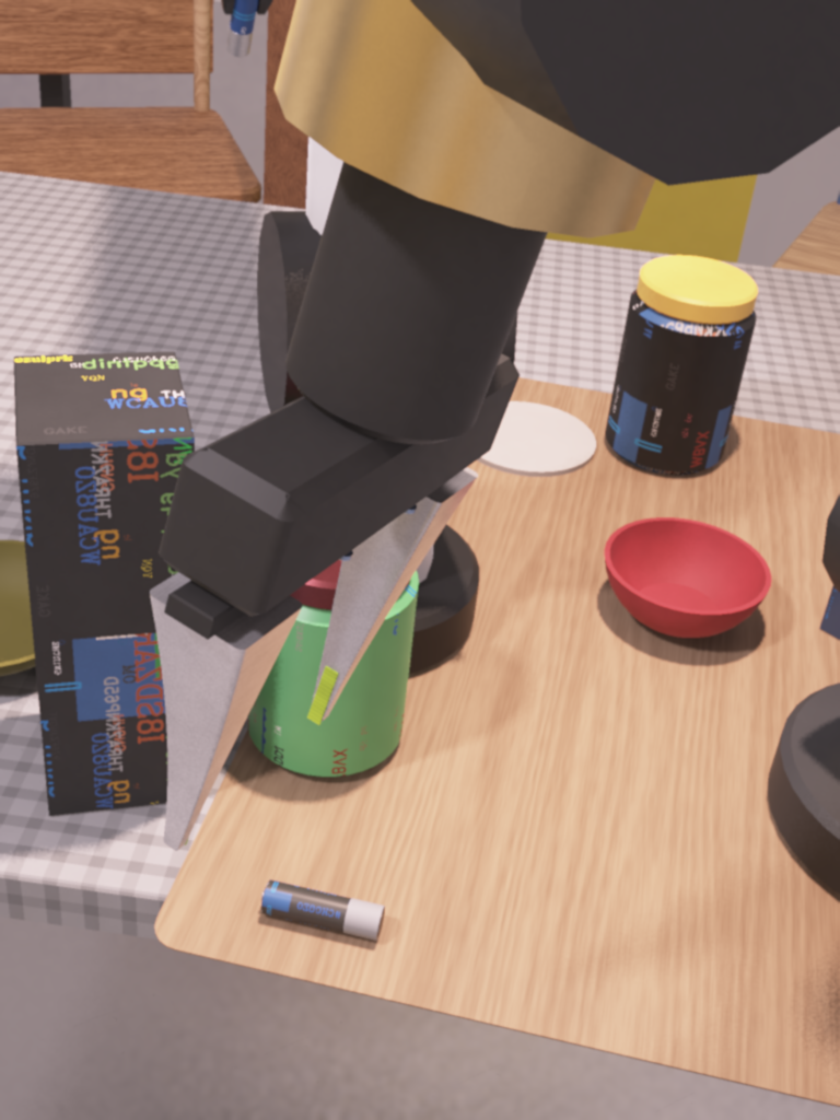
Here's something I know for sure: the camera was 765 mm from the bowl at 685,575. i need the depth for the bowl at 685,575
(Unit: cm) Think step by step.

Depth = 76.5 cm, as given
So the depth is 76.5 cm.
